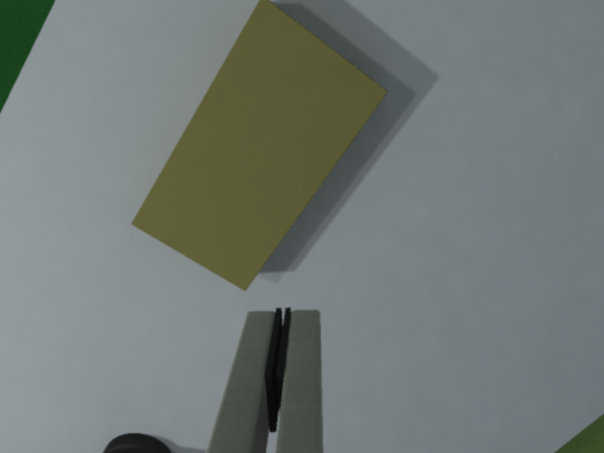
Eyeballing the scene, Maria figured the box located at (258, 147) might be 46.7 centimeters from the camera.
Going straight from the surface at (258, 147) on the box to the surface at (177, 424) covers 37.4 centimeters.
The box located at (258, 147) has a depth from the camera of 36.8 centimeters.
